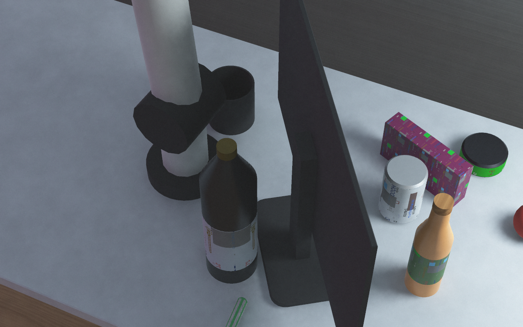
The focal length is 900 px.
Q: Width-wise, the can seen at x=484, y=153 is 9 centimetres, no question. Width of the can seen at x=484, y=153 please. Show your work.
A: Actual span ≈ 9.0 cm, as given
So the width is 9.0 cm.
